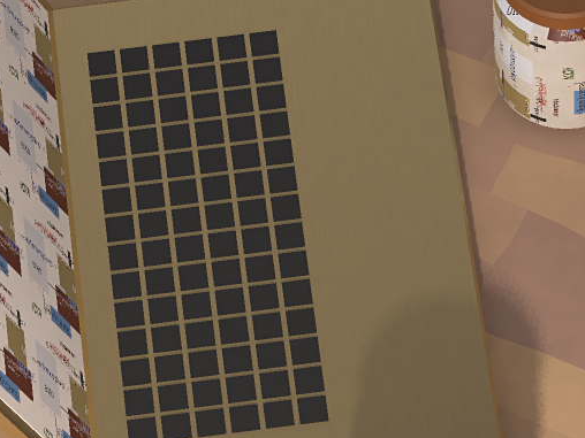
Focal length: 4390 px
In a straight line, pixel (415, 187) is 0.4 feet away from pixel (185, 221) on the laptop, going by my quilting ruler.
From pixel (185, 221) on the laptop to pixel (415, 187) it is 0.4 feet.
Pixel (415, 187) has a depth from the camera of 7.6 feet.
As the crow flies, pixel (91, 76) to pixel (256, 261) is 0.5 feet.
